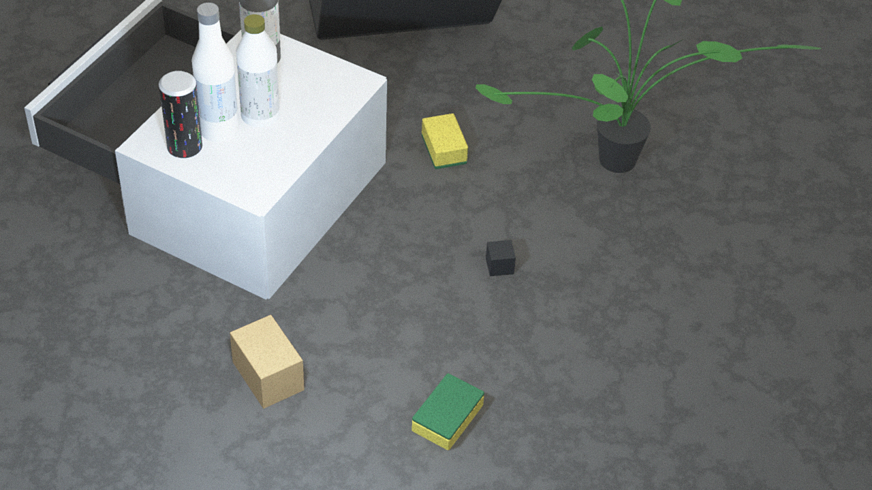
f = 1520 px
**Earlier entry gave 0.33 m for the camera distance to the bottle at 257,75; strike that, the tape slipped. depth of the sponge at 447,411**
2.17 m

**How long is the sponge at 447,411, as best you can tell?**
0.1 m

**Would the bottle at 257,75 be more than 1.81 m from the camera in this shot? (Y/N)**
Y

